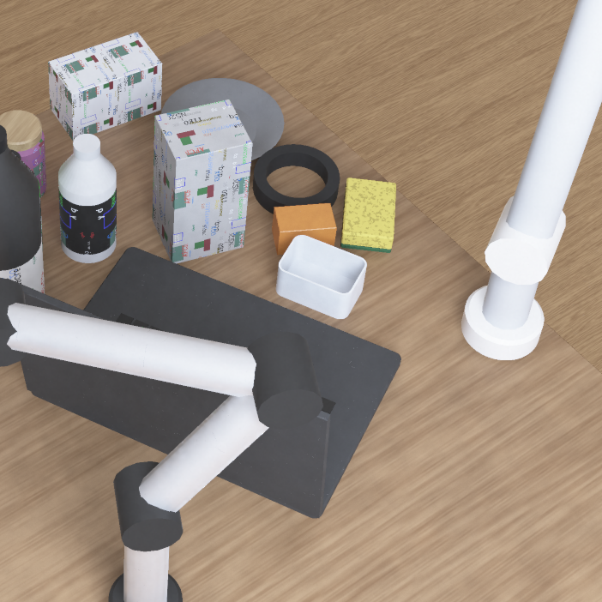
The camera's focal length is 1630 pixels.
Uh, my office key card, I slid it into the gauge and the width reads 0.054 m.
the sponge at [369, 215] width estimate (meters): 0.06
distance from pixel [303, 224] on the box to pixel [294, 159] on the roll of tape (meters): 0.14
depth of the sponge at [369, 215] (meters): 1.92
